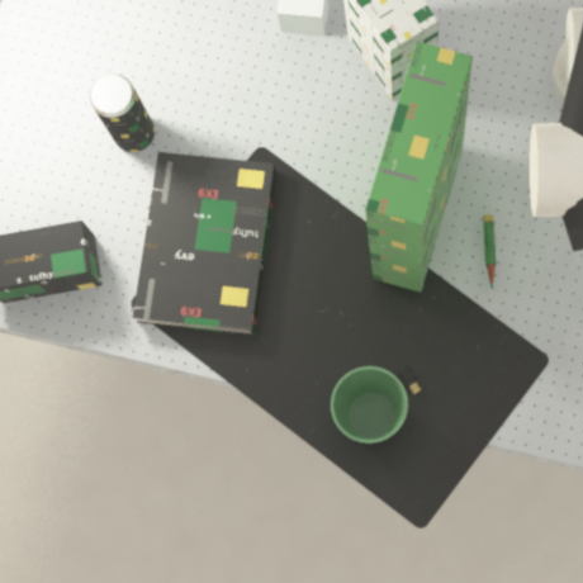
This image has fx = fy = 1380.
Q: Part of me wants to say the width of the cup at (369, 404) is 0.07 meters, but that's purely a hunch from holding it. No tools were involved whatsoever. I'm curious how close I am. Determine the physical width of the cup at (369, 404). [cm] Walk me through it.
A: Depth ~ 156.0 cm
Opposite edges: (331, 404), (407, 404)
Apparent span = 407 - 331 = 76 px
Actual span = depth * apparent span / focal length = 156.0 * 76 / 1380 = 8.6 cm
